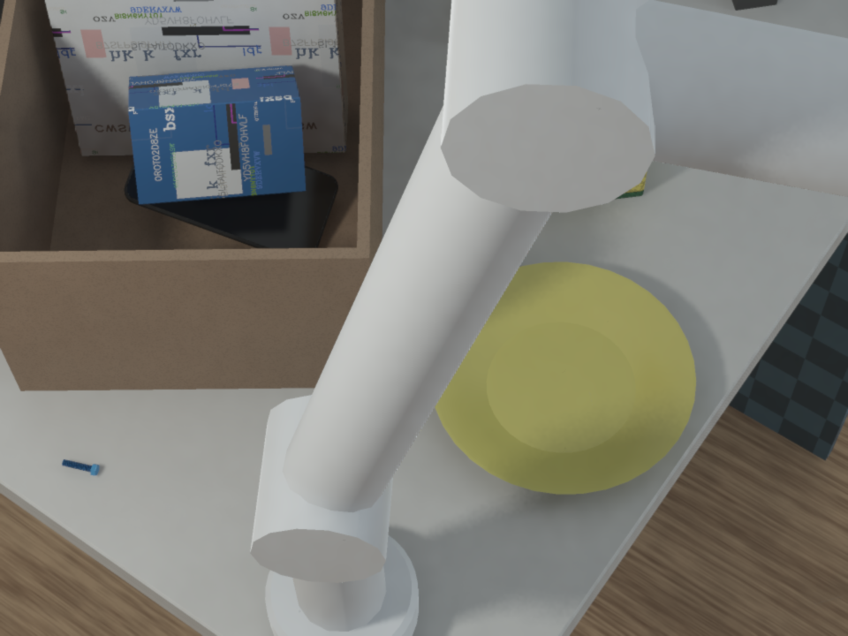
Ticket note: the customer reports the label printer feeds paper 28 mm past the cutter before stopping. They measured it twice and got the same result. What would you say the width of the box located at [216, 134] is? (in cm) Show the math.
Depth ~ 114.6 cm
Opposite edges: (131, 140), (301, 127)
Apparent size = sqrt((301 - 131)**2 + (140 - 127)**2) = 170 px
Focal length ~ 1650 px
Actual size = depth * apparent size / focal length = 114.6 * 170 / 1650 = 11.8 cm
